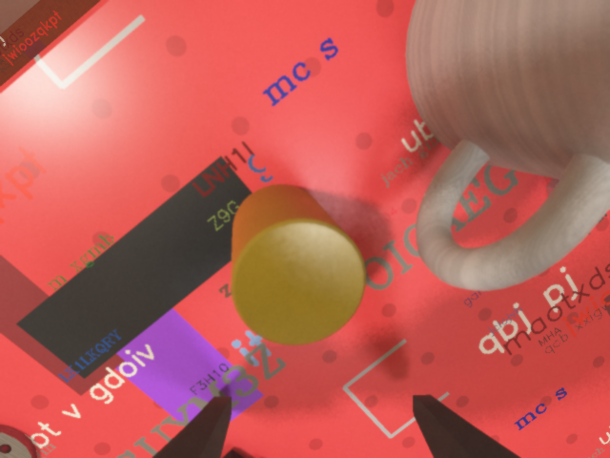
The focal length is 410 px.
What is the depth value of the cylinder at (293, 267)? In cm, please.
9.4 centimeters.

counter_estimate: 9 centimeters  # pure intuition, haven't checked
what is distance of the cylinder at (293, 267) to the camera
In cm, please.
9.4 centimeters.

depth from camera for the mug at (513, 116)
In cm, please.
9.1 centimeters.

